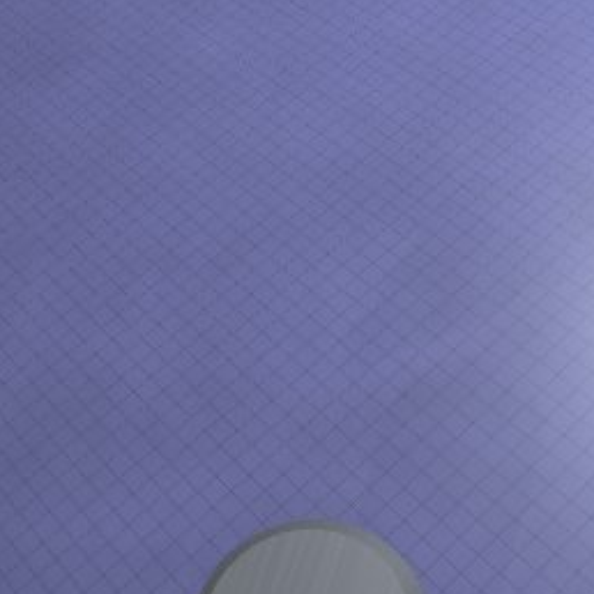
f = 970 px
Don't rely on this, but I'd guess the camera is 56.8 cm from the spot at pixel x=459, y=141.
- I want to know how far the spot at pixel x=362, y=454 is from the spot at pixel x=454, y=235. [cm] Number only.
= 11.1
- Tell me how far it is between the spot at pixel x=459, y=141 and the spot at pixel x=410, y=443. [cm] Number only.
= 15.7
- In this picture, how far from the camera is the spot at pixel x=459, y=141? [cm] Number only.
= 45.4
